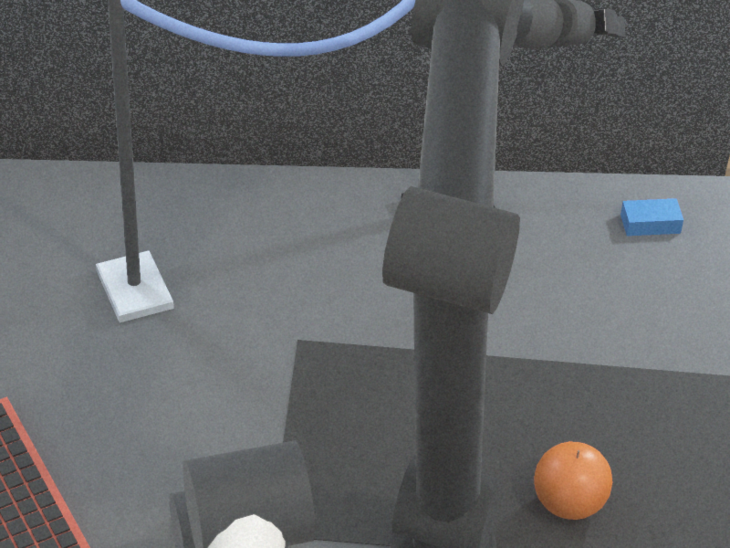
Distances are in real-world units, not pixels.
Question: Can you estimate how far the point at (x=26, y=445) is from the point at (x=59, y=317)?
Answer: 0.2 metres

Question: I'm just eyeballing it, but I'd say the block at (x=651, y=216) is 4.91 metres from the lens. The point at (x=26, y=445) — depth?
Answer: 1.96 metres

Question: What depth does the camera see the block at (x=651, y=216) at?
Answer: 2.24 metres

